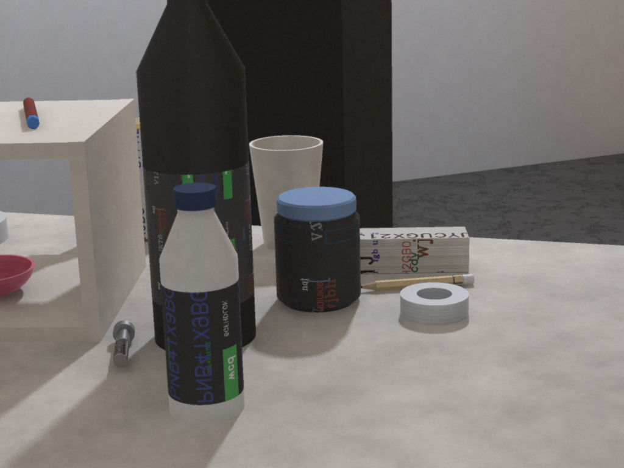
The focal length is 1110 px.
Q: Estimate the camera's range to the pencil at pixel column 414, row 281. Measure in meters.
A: 1.069 metres
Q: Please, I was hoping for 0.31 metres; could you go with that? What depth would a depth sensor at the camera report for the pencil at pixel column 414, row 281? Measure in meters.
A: 1.069 metres
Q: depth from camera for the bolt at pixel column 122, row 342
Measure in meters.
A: 0.919 metres
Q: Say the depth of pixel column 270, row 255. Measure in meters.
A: 1.187 metres
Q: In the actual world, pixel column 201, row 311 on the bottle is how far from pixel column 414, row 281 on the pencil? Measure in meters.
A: 0.34 metres
